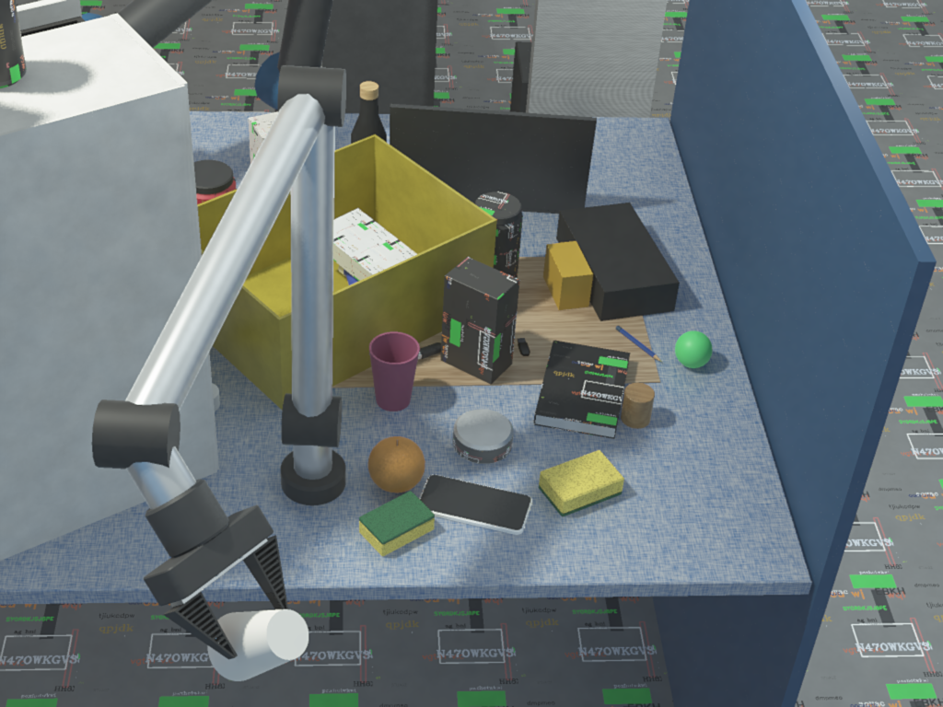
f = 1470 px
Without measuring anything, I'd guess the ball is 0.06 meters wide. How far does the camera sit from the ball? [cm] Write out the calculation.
True size ≈ 5.4 cm
Edge pixels: (677, 357), (709, 341)
Size in pixels = √((709 - 677)² + (357 - 341)²) = 36 px
Depth = focal length × true size / size in pixels = 1470 × 5.4 / 36 = 220.5 cm
